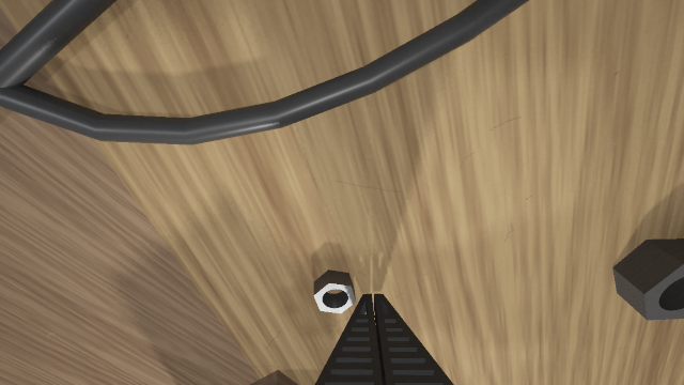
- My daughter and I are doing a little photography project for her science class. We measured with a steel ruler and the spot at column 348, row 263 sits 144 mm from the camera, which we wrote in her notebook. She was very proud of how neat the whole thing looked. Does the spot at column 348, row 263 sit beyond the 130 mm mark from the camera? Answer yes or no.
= yes
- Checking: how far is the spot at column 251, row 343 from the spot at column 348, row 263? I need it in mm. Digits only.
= 68
